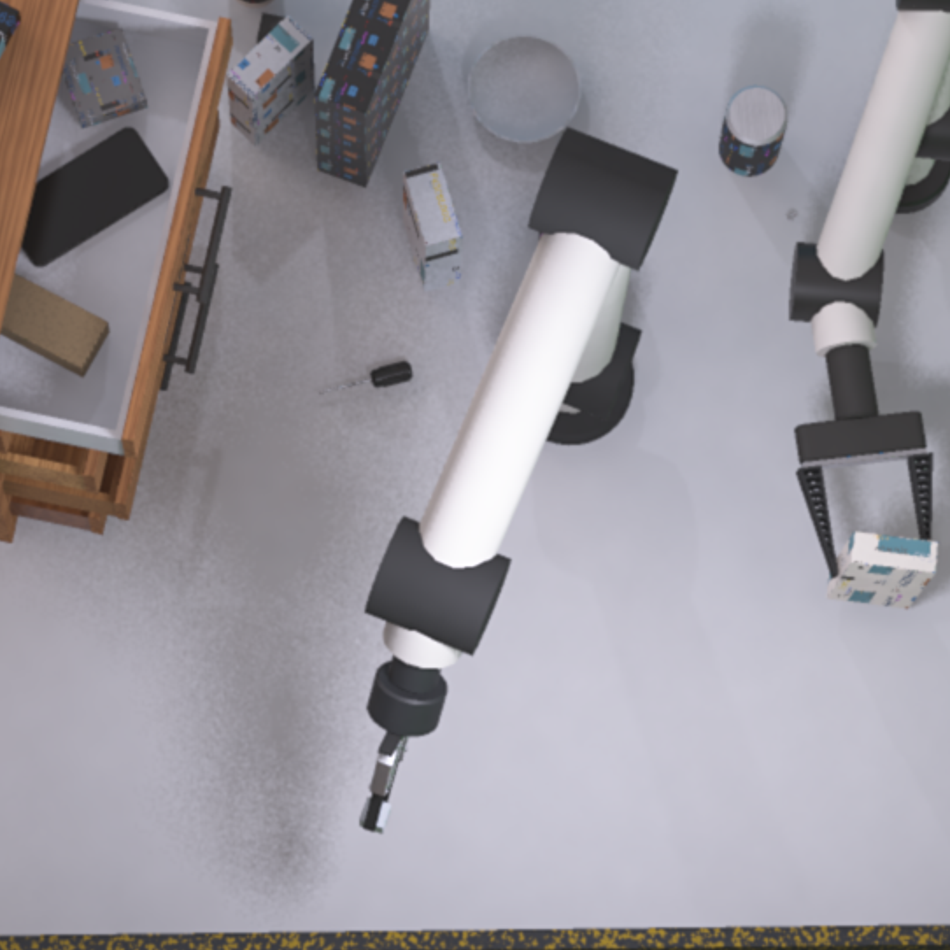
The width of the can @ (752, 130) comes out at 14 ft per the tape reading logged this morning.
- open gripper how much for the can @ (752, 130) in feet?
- I think there's been a mix-up: it looks like 0.2 ft, not 14 ft.
